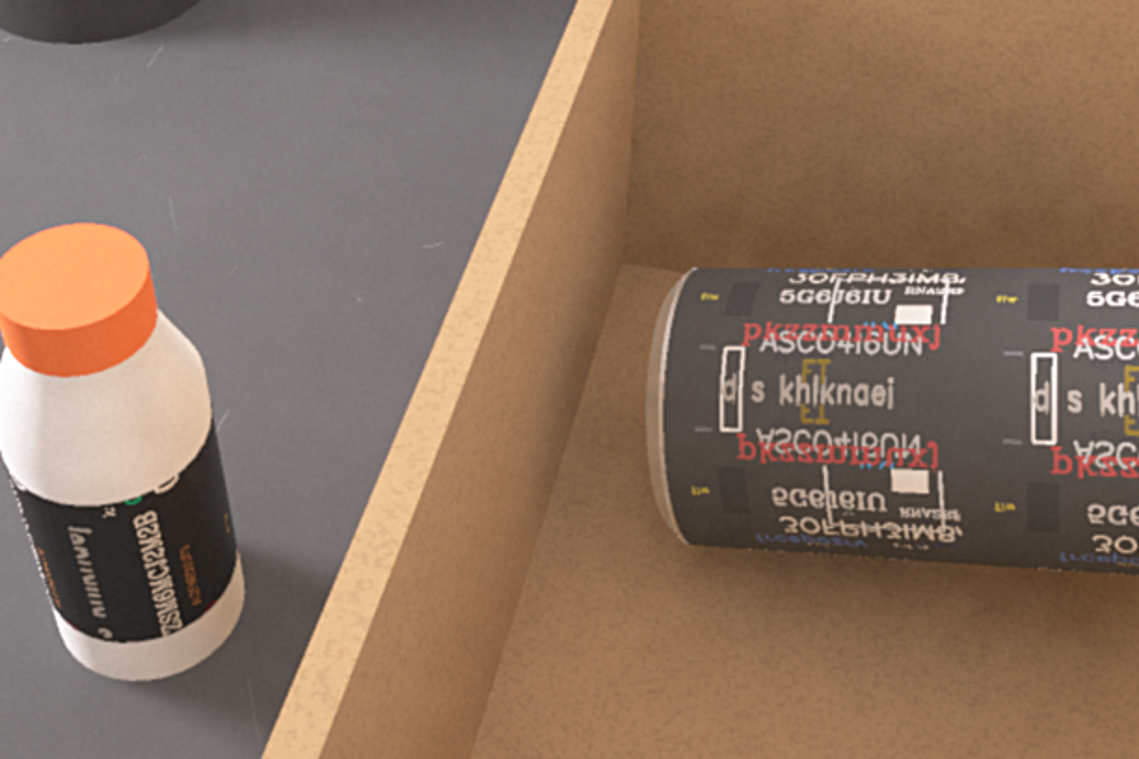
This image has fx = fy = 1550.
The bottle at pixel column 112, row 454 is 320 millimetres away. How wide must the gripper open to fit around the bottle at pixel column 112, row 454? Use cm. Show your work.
Depth ≈ 32.0 cm (as stated)
Edge pixels: (11, 482), (214, 420)
Apparent span = √((214 - 11)² + (482 - 420)²) = 212 px
Actual span = depth × apparent span / focal length = 32.0 × 212 / 1550 = 4.4 cm
